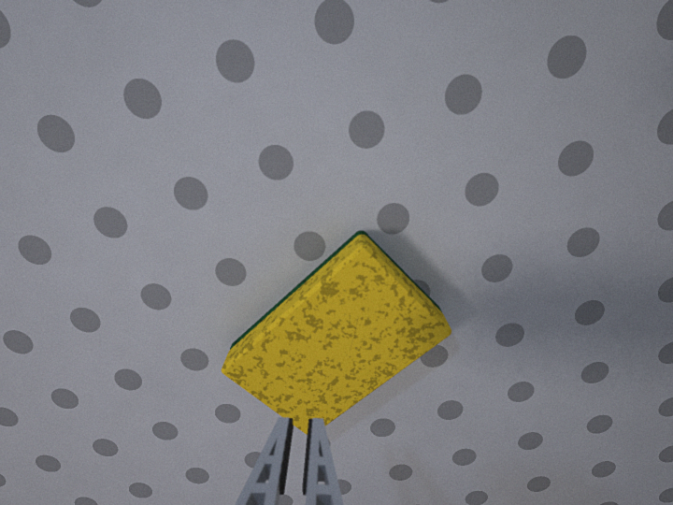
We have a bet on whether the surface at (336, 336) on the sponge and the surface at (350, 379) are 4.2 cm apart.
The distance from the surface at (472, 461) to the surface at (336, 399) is 13.7 cm.
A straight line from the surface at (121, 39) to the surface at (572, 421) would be 35.7 cm long.
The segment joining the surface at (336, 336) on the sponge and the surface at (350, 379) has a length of 3.1 cm.
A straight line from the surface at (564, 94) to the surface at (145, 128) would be 20.7 cm long.
